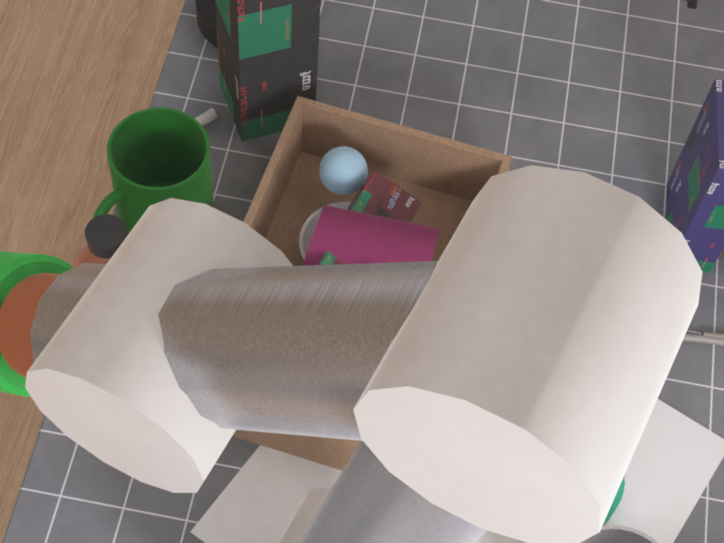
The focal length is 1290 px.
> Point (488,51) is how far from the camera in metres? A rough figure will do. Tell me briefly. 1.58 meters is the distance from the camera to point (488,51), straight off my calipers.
It's 1.58 meters away.
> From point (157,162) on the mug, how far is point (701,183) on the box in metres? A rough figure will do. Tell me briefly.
I get 0.58 meters.
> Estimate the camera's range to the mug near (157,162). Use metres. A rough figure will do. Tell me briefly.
1.41 meters from the camera.
